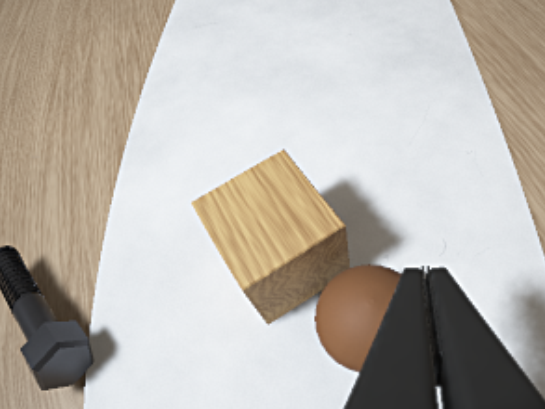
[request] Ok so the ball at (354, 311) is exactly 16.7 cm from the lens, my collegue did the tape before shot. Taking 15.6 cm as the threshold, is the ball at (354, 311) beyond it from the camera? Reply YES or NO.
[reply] YES
